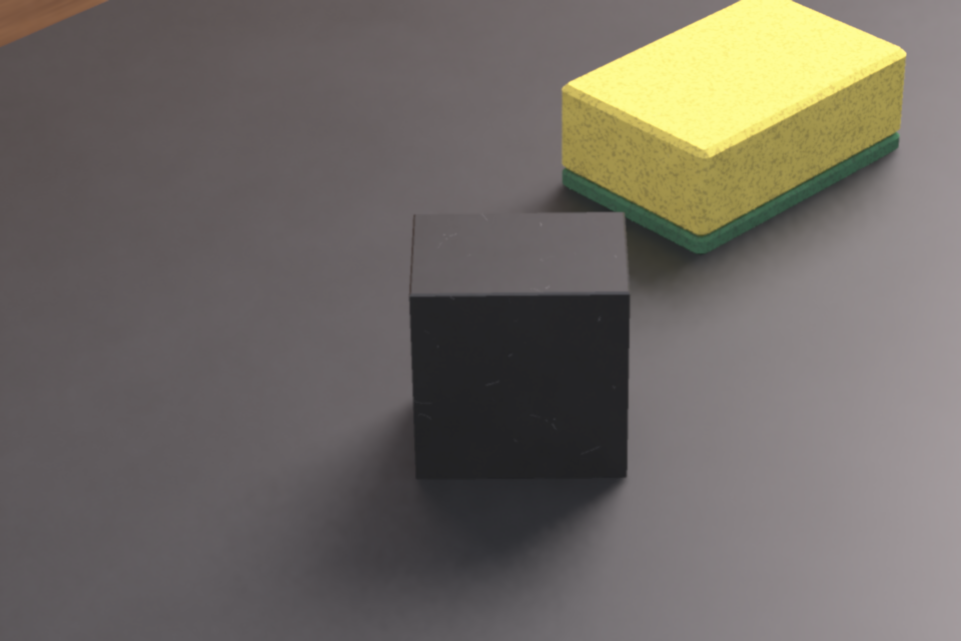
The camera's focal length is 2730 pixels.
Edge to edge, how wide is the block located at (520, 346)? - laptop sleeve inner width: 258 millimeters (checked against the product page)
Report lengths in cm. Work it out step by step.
Distance from the camera ≈ 72.5 cm
Edges: (411, 346), (629, 344)
Apparent size = √((629 − 411)² + (346 − 344)²) = 218 px
Physical size = distance from the camera × apparent size / focal length = 72.5 × 218 / 2730 = 5.8 cm
